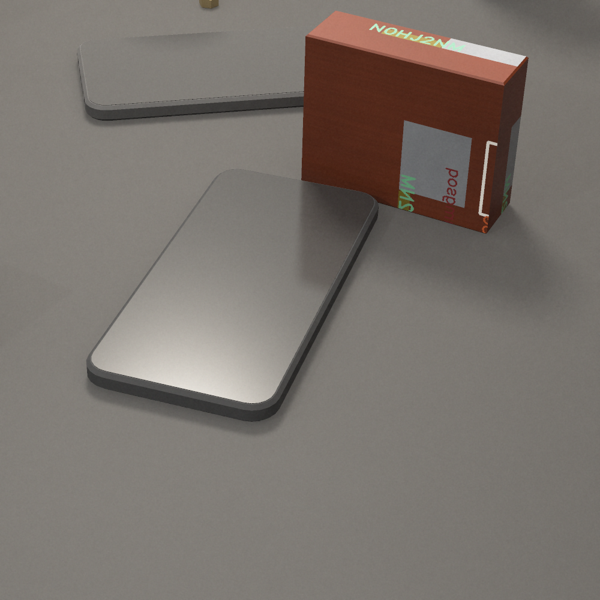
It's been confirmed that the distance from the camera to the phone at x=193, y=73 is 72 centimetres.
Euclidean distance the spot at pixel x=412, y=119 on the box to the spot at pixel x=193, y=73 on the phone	15.2 centimetres
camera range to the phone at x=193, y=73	72 centimetres
